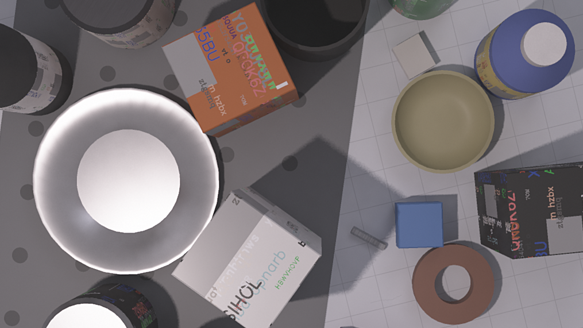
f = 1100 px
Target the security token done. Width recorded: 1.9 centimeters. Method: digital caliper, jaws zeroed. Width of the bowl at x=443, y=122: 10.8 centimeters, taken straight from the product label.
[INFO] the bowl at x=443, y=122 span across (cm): 10.8
